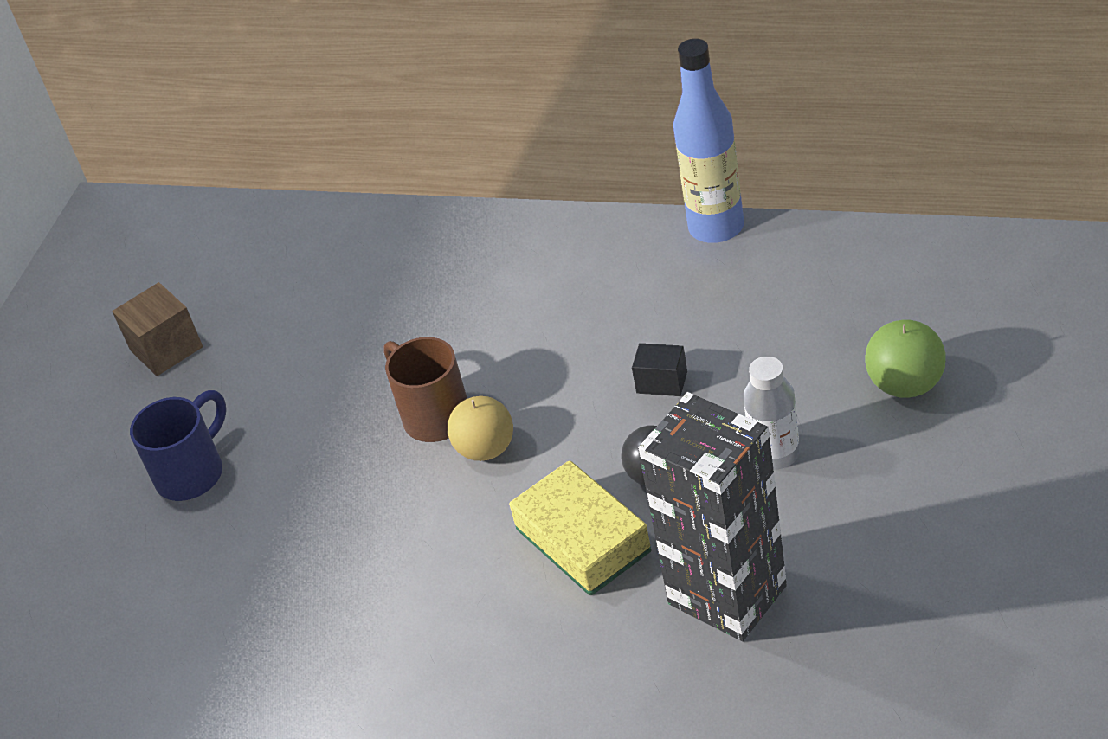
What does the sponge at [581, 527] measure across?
about 0.08 m
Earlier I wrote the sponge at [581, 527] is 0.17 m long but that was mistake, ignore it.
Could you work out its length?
about 0.12 m
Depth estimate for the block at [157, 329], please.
about 1.89 m
